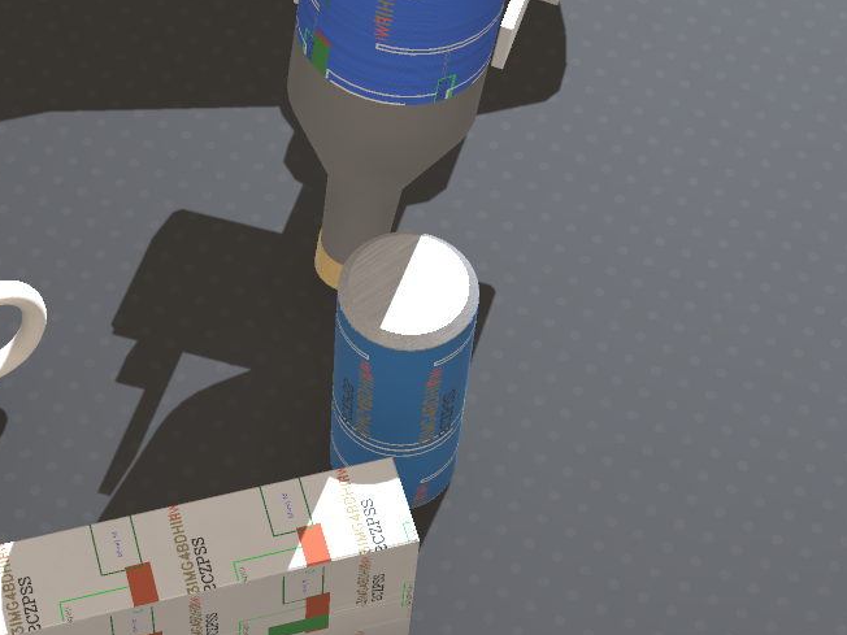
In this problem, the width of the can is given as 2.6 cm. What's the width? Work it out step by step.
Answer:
Real span ≈ 2.6 cm (given)
So the width is 2.6 cm.
